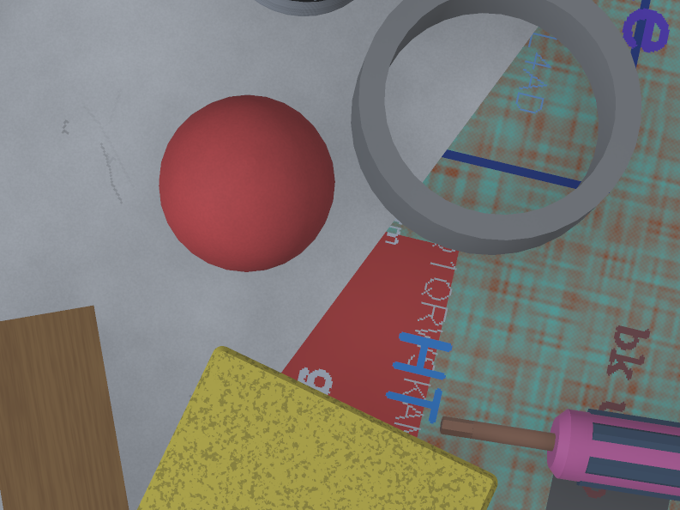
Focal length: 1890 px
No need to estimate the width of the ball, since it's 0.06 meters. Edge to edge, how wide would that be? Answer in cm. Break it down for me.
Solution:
True span = 6.0 cm, as given
Answer: 6.0 cm
